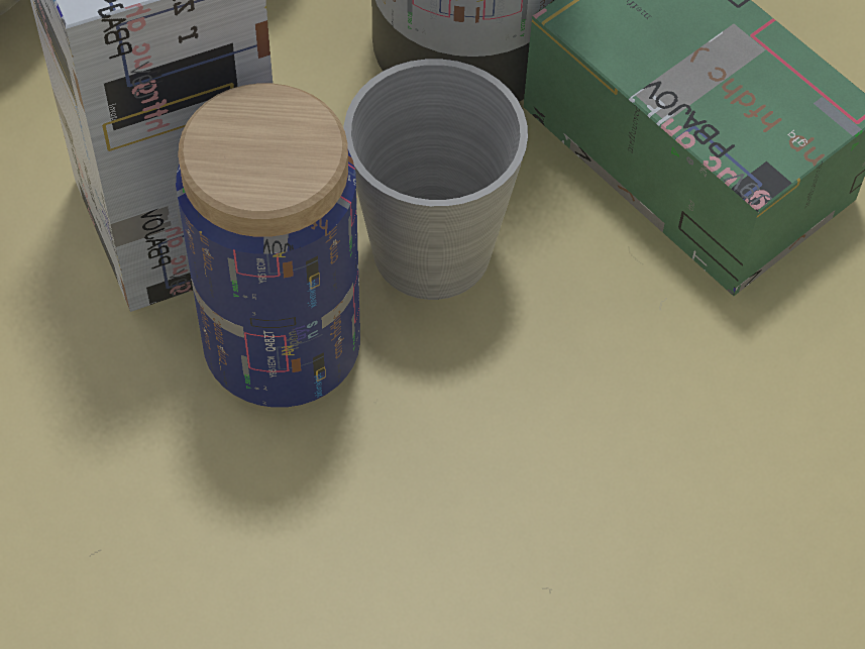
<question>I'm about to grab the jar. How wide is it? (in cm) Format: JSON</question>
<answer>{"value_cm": 6}</answer>
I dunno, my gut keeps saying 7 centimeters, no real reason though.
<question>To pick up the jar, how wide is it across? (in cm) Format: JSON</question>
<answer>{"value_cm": 6}</answer>
